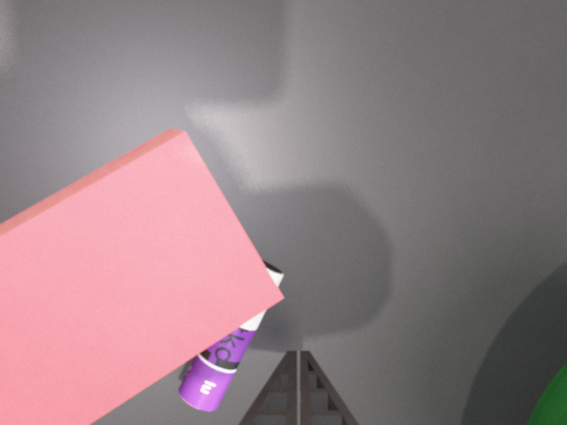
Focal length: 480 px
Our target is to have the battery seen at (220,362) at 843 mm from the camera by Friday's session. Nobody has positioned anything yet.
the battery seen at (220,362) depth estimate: 151 mm
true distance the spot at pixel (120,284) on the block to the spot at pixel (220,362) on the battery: 67 mm
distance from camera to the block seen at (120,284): 94 mm
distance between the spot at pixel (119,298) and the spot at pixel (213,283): 19 mm
